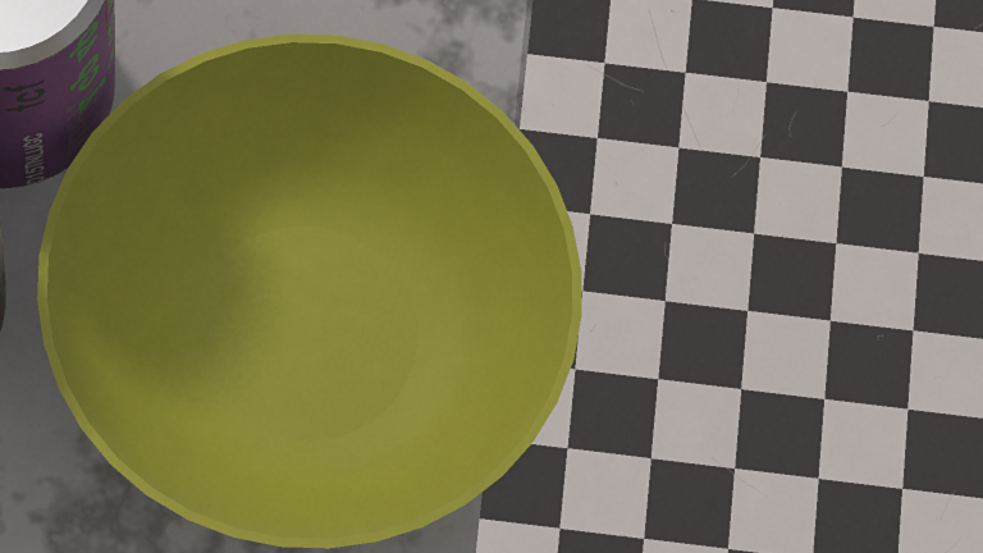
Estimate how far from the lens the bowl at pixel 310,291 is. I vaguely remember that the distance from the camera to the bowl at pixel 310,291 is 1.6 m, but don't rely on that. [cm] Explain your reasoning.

Real size ≈ 16.9 cm
Edges: (37, 290), (580, 290)
Size in the image = 580 - 37 = 543 px
Focal length ≈ 4590 px
Distance = focal length · real size / size in the image = 4590 · 16.9 / 543 = 142.9 cm
